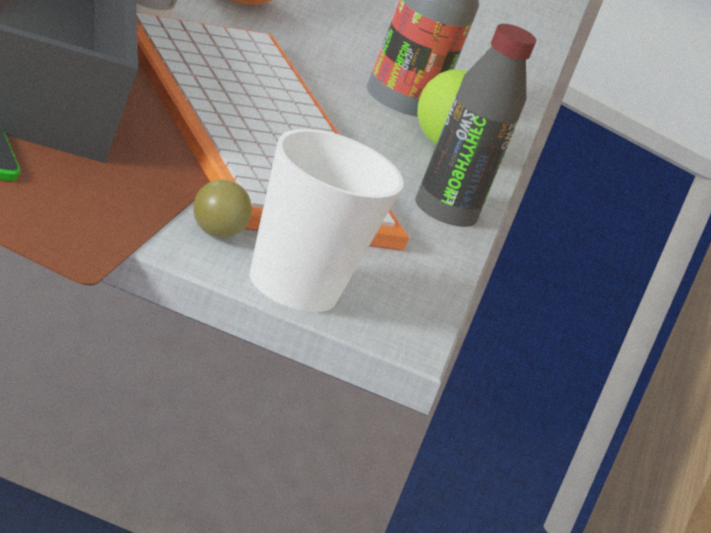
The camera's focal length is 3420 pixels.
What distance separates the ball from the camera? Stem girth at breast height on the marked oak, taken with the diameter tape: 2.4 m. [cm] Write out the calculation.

Actual size ≈ 3.9 cm
Endpoints: (193, 208), (251, 208)
Apparent size = 251 − 193 = 58 px
Distance = focal length × actual size / apparent size = 3420 × 3.9 / 58 = 230.0 cm
